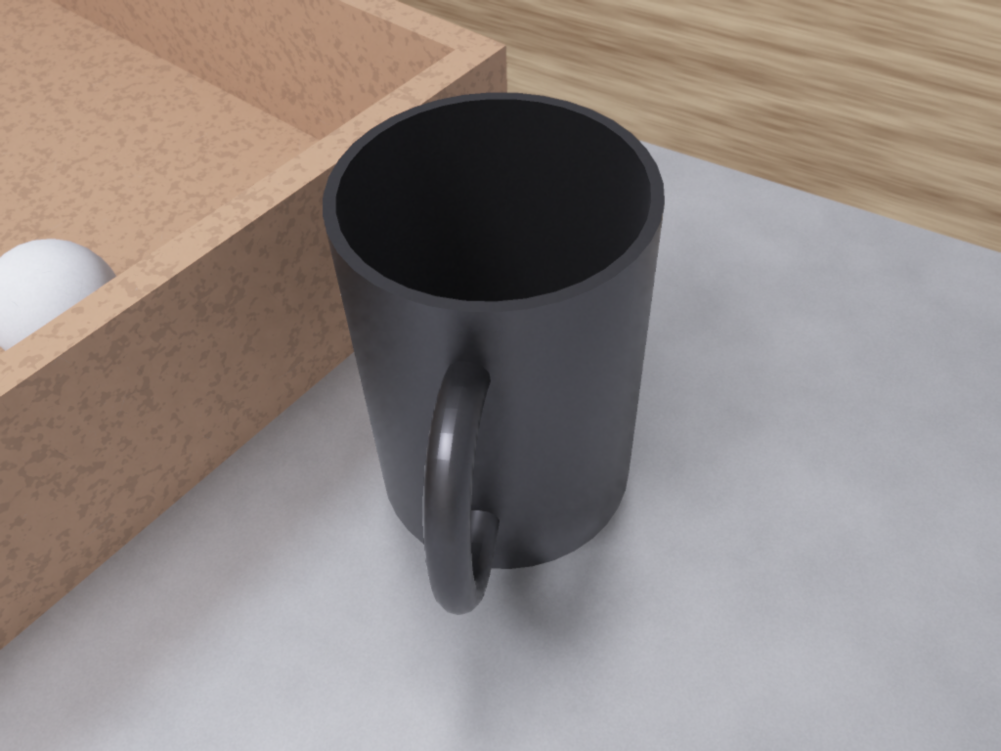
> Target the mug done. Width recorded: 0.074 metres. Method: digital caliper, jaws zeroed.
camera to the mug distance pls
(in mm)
Approx. 202 millimeters
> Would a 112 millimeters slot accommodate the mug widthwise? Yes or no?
Yes
